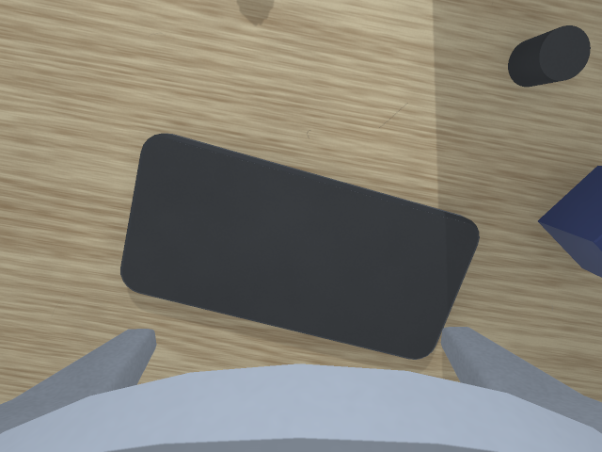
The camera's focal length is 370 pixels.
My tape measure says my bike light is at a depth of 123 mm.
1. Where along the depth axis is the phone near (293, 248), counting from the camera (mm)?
around 159 mm
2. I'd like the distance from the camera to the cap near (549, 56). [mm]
around 131 mm
